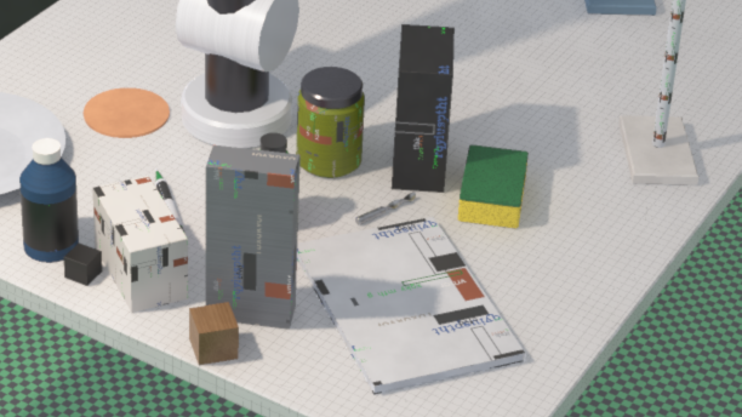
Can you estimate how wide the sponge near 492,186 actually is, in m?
0.07
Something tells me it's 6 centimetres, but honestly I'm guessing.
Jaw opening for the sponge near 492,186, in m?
0.07
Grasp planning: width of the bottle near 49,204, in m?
0.06
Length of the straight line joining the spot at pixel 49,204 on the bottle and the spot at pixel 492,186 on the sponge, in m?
0.5
